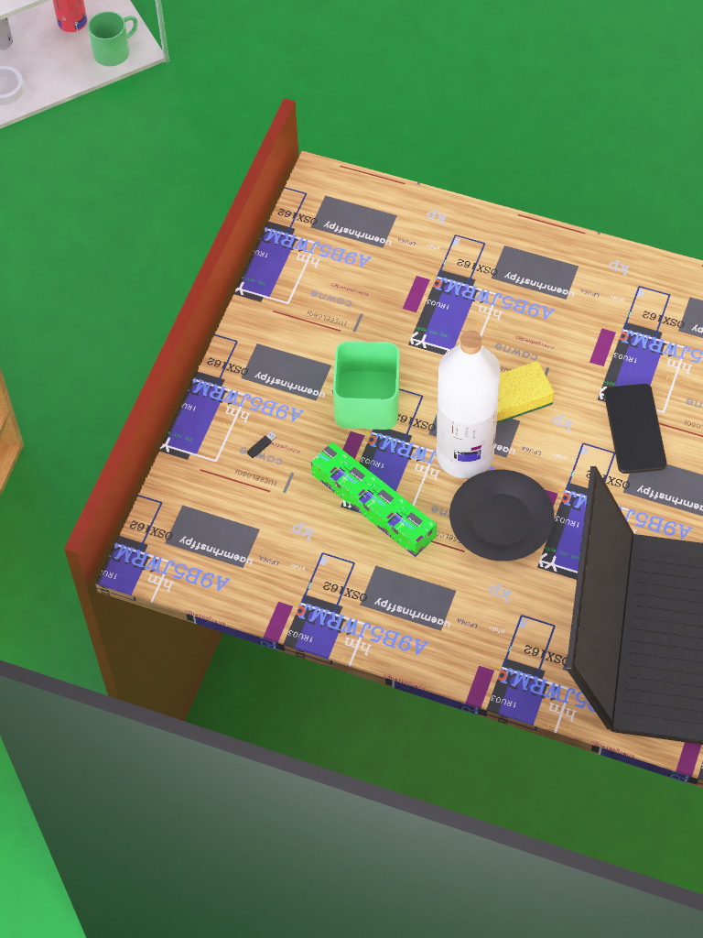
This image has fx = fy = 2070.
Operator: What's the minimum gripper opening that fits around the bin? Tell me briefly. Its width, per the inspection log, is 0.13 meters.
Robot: 0.13 meters wide.
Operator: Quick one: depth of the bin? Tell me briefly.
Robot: 4.12 meters from the camera.
